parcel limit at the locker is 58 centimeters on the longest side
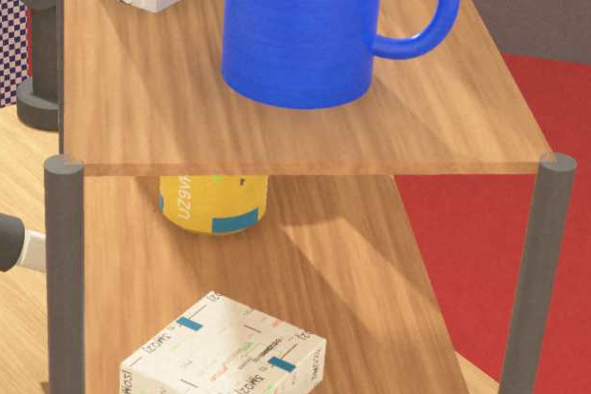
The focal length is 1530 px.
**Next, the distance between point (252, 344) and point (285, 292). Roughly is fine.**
Roughly 10 centimeters

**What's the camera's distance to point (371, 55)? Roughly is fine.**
Roughly 71 centimeters

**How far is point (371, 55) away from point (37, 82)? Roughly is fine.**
Roughly 115 centimeters

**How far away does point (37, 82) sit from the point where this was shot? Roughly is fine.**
Roughly 181 centimeters

